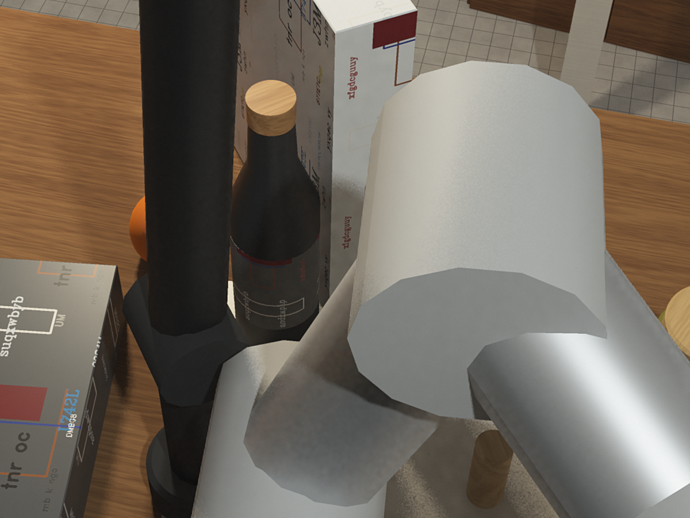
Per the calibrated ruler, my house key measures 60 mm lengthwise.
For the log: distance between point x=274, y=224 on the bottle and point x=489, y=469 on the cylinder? 204 mm
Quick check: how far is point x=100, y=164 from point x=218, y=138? 468 mm
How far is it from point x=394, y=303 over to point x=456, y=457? 434 mm
